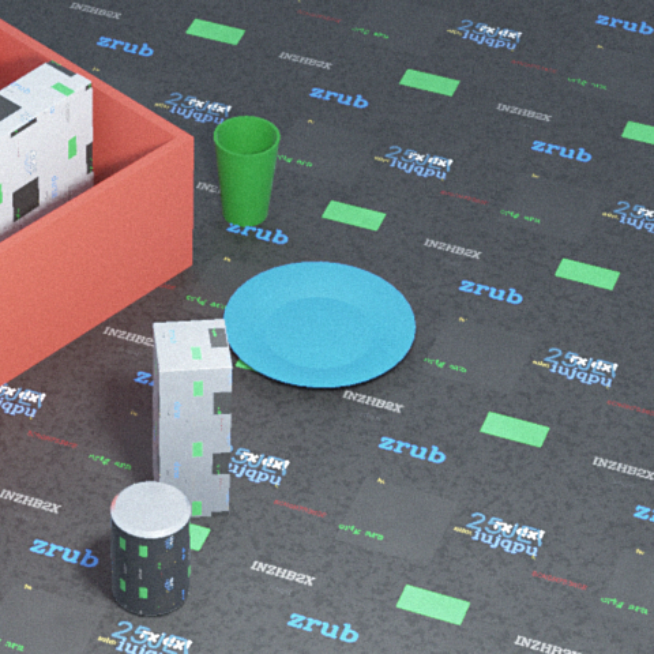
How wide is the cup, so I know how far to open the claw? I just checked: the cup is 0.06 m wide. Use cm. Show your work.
True size ≈ 6.0 cm (from the question)
No estimate is needed, so the answer is 6.0 cm.
